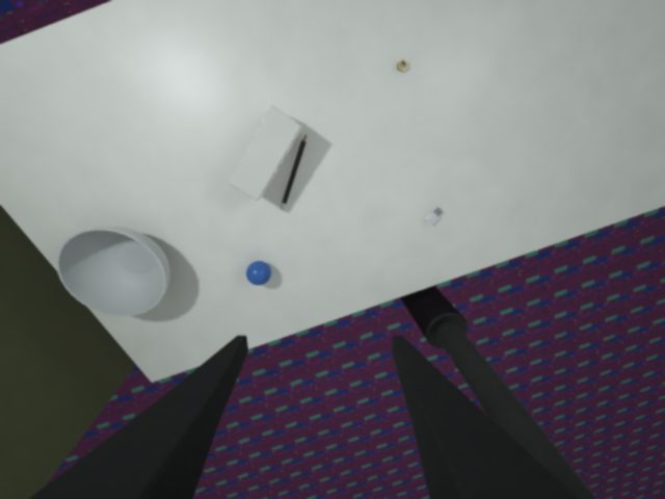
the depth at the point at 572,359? 182.8 centimeters
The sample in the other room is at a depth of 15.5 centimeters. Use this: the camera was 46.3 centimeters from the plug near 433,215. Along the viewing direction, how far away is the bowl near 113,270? 44.4 centimeters
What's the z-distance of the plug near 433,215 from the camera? 46.3 centimeters
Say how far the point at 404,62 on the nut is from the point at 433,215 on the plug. 23.6 centimeters
